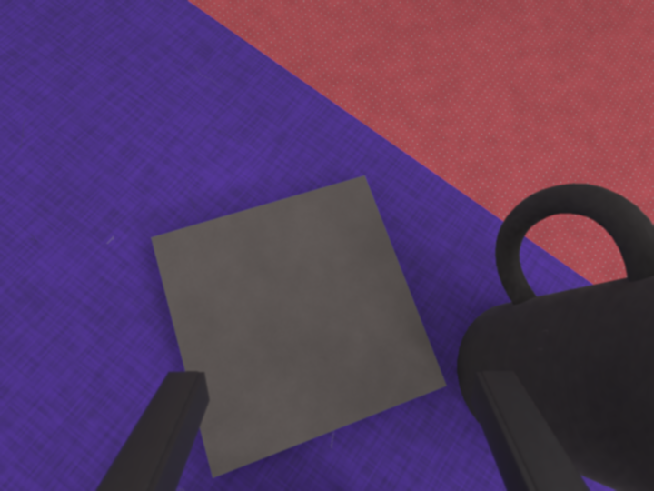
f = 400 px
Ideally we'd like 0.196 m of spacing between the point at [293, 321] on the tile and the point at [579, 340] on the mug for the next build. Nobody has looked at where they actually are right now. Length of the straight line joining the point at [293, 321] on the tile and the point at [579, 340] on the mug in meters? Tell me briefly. Roughly 0.109 m in a straight line.
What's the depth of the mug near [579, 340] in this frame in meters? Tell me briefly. 0.114 m from the camera.
